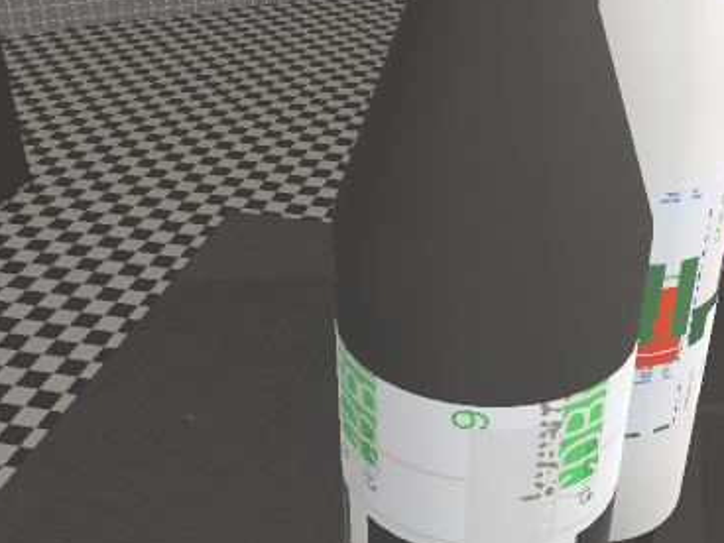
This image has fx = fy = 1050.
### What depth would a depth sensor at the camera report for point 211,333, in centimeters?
I'd say 41 centimeters.

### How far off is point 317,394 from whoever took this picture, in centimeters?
The camera is 37.5 centimeters from point 317,394.

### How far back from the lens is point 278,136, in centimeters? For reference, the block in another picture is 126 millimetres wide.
Point 278,136 sits about 232.3 centimeters away.

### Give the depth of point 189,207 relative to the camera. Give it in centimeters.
The camera is 204.3 centimeters from point 189,207.

